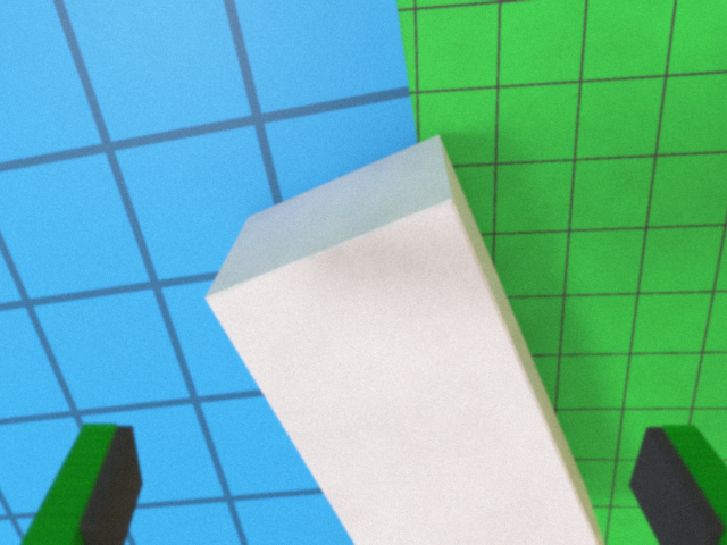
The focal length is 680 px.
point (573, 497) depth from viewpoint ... 191 mm.
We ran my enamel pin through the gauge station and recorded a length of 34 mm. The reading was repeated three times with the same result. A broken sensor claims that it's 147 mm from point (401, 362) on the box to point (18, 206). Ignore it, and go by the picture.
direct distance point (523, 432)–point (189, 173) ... 126 mm.
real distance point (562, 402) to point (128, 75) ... 182 mm.
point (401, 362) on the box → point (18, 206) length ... 142 mm.
